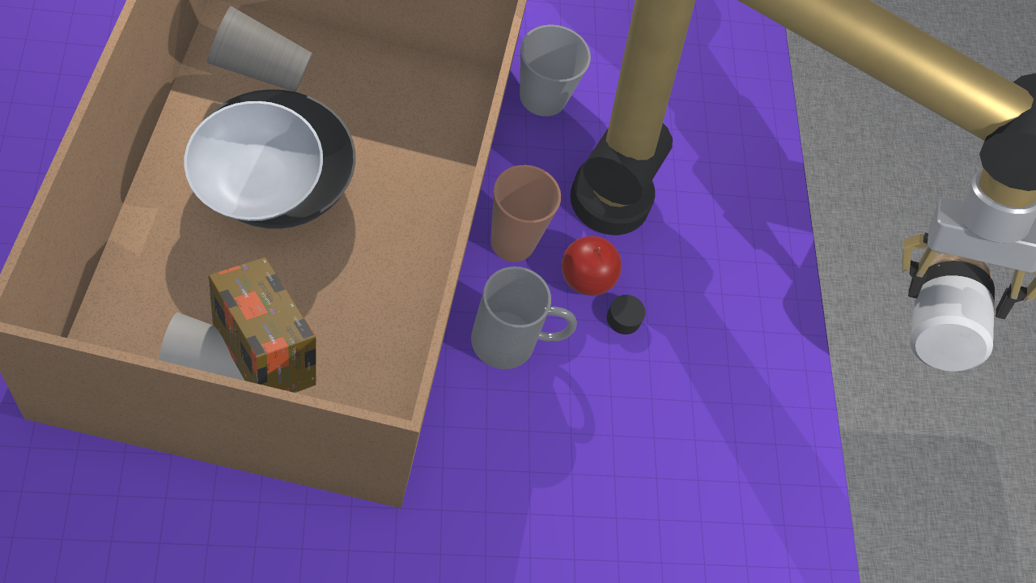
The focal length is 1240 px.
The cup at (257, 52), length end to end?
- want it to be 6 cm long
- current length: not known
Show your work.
Distance: about 140.2 cm
Endpoints: (216, 33), (305, 71)
Apparent size = sqrt((305 - 216)^2 + (71 - 33)^2) = 97 px
True size = distance * apparent size / focal length = 140.2 * 97 / 1240 = 11.0 cm
